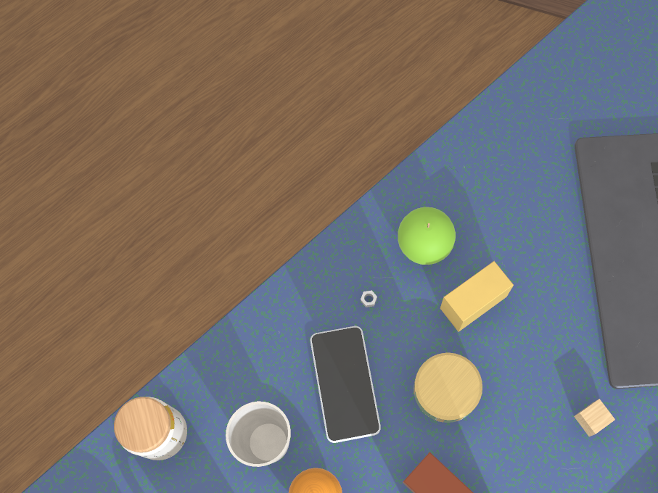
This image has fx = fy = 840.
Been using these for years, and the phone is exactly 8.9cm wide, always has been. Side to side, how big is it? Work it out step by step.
Physical span ≈ 8.9 cm (given)
So the width is 8.9 cm.
